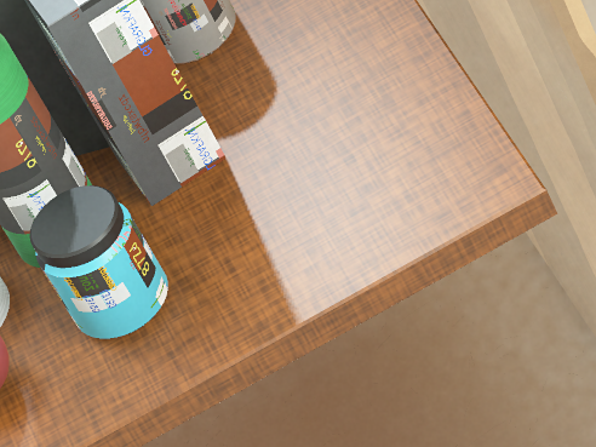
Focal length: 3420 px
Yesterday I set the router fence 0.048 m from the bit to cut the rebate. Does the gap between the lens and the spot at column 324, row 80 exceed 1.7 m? Yep
